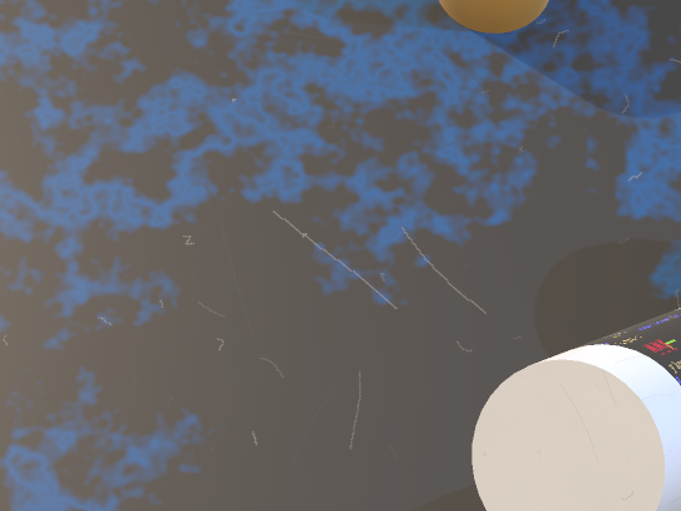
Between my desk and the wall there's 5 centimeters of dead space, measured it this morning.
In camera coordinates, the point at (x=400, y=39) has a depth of 214 centimeters.
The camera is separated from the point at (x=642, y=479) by 149 centimeters.
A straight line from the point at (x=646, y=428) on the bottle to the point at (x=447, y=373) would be 56 centimeters long.
